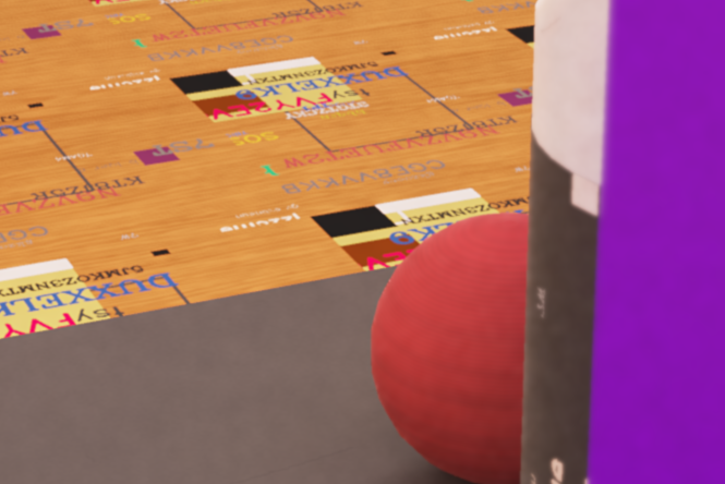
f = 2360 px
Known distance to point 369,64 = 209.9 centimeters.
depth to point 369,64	209.9 centimeters
